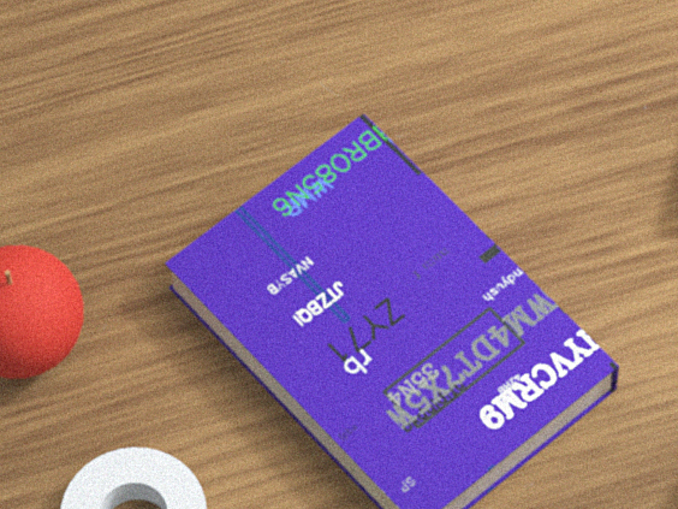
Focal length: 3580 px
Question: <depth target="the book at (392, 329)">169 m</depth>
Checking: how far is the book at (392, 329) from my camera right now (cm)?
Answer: About 169 centimetres, going by the photo. Is 169 m a typo?

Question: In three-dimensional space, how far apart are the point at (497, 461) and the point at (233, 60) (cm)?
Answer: Roughly 27 centimetres

